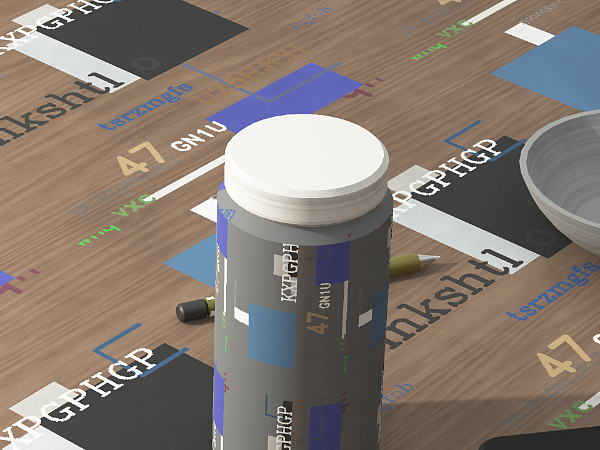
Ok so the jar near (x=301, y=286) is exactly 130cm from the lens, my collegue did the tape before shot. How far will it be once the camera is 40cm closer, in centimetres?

90cm

